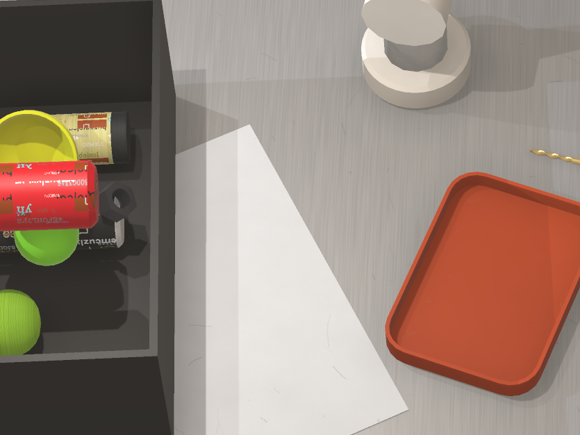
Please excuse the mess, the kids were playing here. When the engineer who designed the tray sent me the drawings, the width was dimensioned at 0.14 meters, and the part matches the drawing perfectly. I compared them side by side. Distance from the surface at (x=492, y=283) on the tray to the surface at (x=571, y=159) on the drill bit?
Approx. 0.14 meters.
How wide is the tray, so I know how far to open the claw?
0.14 meters.
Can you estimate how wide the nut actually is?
Approx. 0.03 meters.
